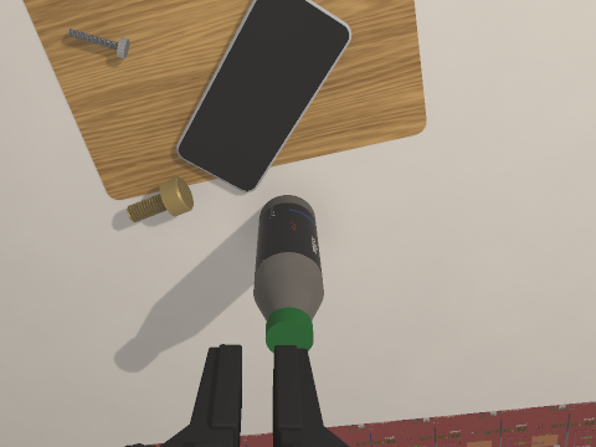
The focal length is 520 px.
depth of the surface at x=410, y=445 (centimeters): 197
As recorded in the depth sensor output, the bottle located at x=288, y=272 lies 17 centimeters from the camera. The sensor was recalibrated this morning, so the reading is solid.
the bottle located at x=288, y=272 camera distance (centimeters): 17
